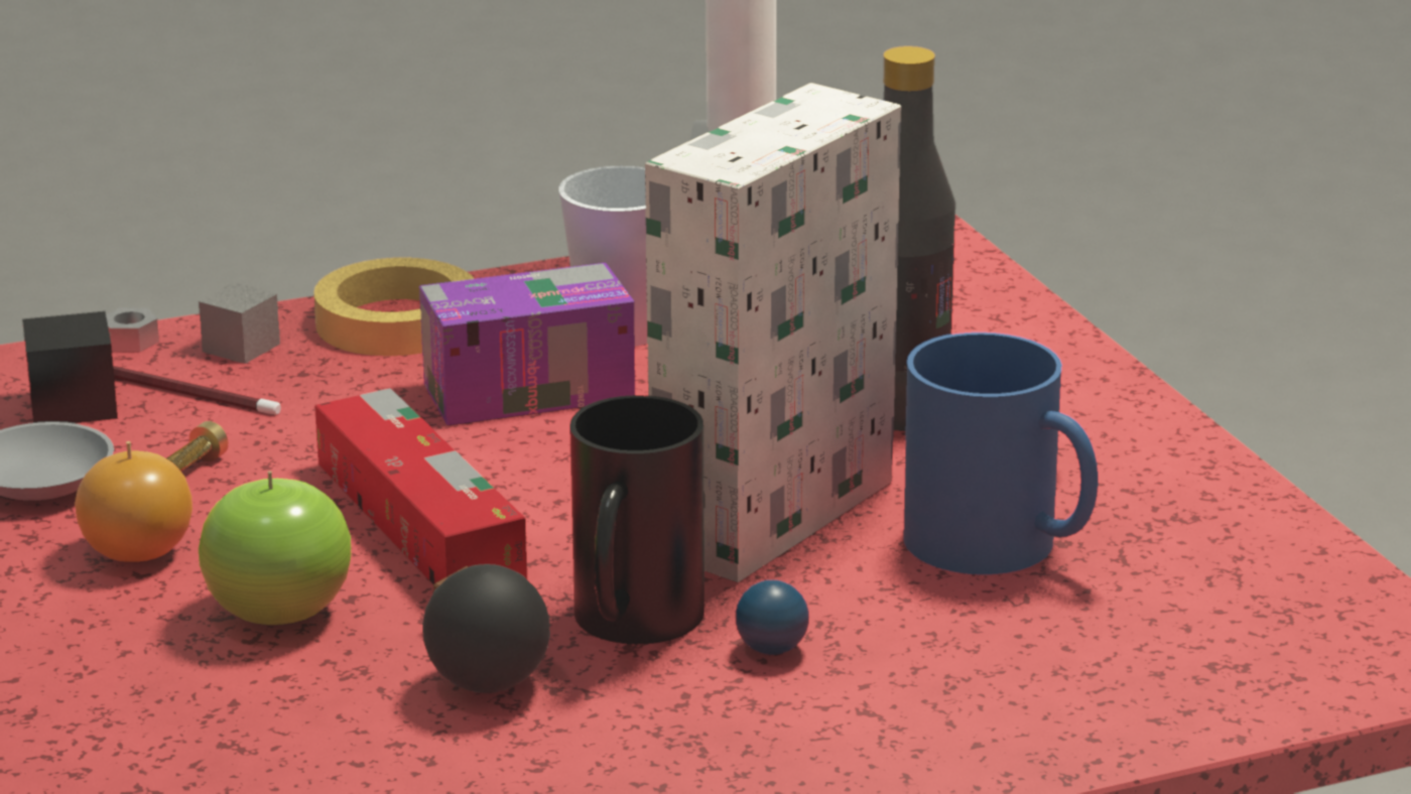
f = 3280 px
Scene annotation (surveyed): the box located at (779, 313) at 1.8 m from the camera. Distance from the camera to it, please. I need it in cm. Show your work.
Distance = 180.0 cm (given)
There's nothing to calculate: the depth is 180.0 cm.
